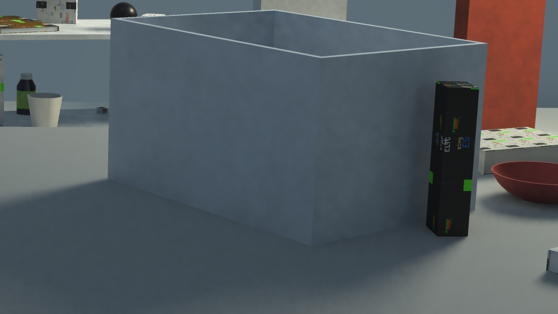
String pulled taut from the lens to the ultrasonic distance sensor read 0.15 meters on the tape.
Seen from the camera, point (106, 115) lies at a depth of 3.4 meters.
